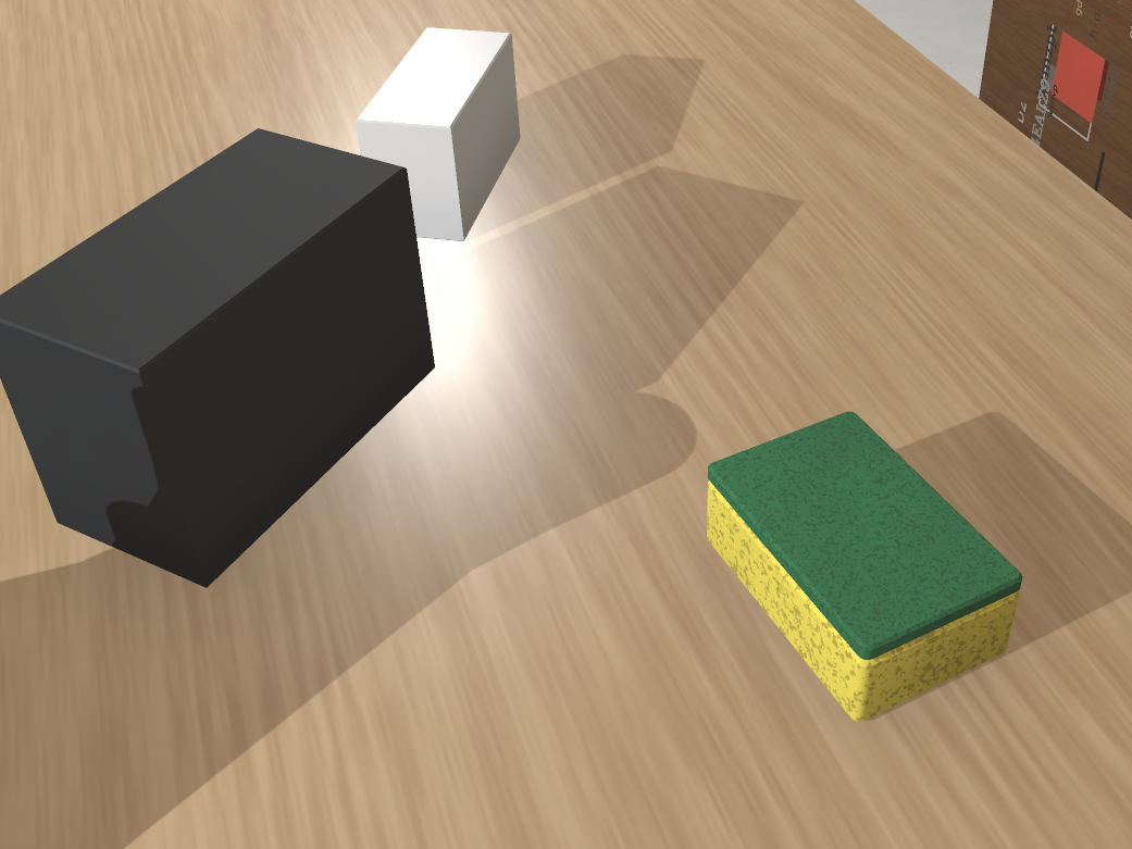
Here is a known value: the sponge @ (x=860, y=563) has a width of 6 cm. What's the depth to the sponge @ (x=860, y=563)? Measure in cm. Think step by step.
True size ≈ 6.0 cm, as given
Opposite edges: (776, 623), (938, 493)
Size in pixels = √((938 − 776)² + (623 − 493)²) = 208 px
Focal length ≈ 1360 px
Distance from the camera = focal length × true size / size in pixels = 1360 × 6.0 / 208 = 39.2 cm
